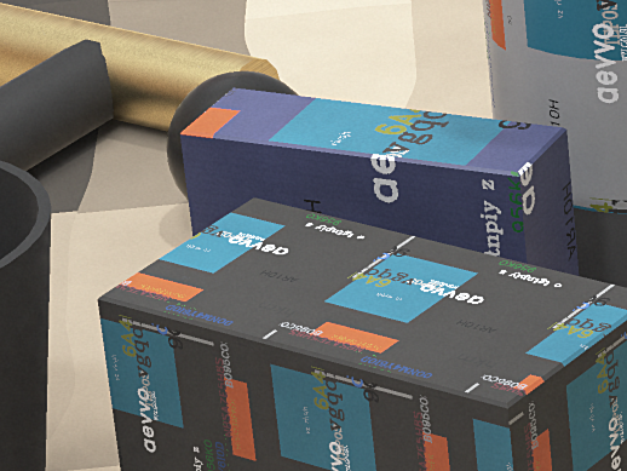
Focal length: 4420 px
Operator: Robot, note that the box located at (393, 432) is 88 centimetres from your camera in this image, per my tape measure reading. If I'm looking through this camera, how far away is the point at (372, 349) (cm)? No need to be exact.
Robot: Approximately 88 centimetres
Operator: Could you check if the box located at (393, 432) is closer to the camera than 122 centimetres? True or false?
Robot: True
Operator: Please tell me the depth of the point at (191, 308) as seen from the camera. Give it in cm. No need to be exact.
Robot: Approximately 91 centimetres
